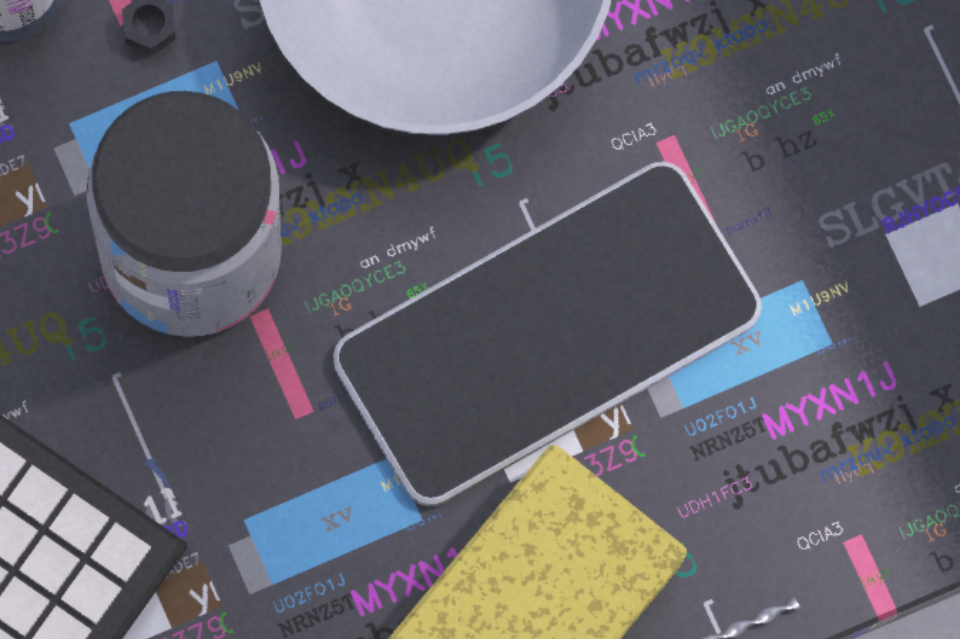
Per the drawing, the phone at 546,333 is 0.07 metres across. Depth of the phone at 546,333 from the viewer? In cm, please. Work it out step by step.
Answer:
Actual size: about 7.0 cm (your figure)
Opposite edges: (499, 249), (595, 418)
Size in the image = sqrt((595 - 499)^2 + (418 - 249)^2) = 194 px
Focal length: about 4040 px
Distance from the camera = focal length * actual size / size in the image = 4040 * 7.0 / 194 = 145.8 cm
